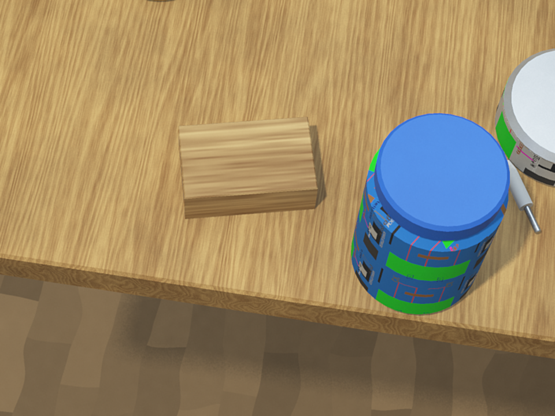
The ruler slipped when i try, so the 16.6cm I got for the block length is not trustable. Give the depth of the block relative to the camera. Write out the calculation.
Real span ≈ 7.8 cm
Edges: (181, 172), (313, 162)
Span in the image = √((313 - 181)² + (172 - 162)²) = 132 px
Focal length ≈ 1290 px
Depth = focal length · real span / span in the image = 1290 · 7.8 / 132 = 76.2 cm
